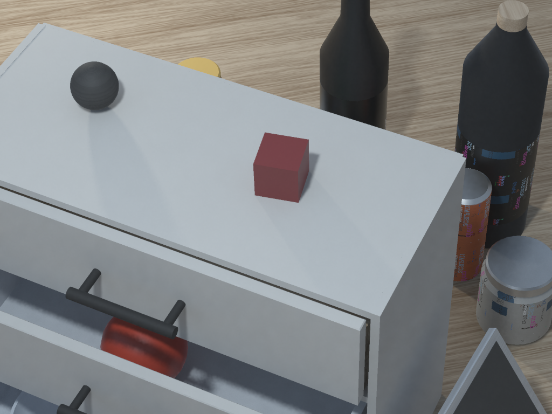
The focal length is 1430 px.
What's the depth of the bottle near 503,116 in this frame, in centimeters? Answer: 145.8 cm.
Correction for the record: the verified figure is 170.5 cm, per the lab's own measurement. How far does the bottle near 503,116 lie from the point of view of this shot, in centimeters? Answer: 170.5 cm.
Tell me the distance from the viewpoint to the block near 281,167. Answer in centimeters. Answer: 136.1 cm.
